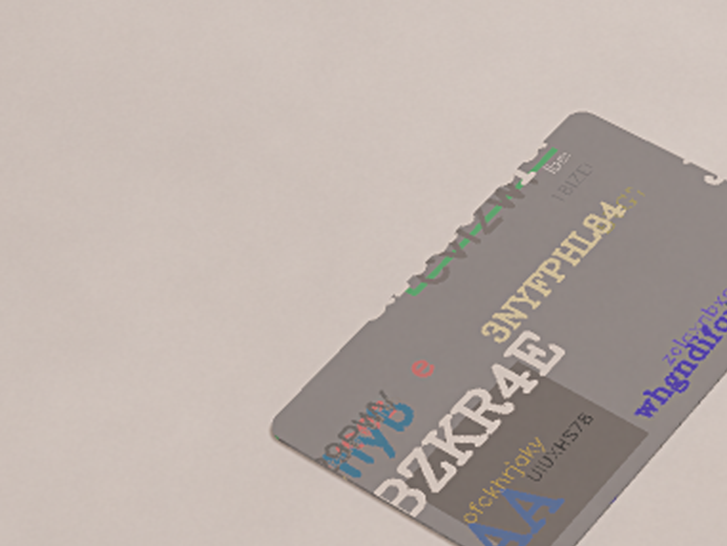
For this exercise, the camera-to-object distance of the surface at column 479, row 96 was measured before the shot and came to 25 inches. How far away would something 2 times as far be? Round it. 50 inches.
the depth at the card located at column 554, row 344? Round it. 23 inches.
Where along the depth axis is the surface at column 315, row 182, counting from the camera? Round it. 25 inches.
